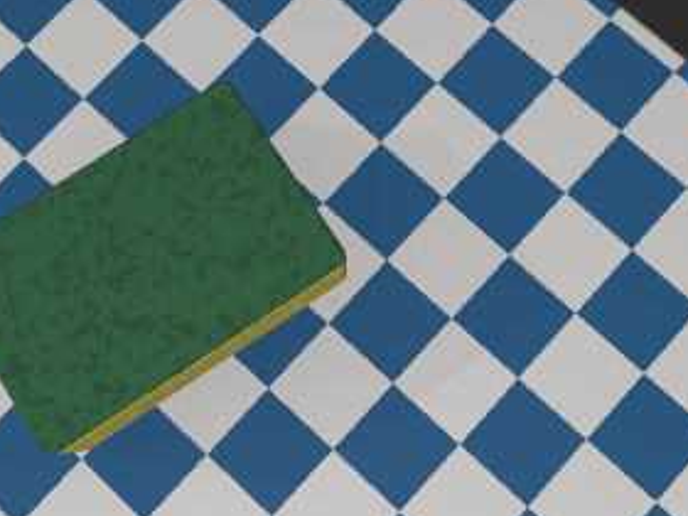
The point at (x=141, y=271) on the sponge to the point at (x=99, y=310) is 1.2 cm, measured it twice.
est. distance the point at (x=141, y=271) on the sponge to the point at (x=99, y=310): 1.2 cm
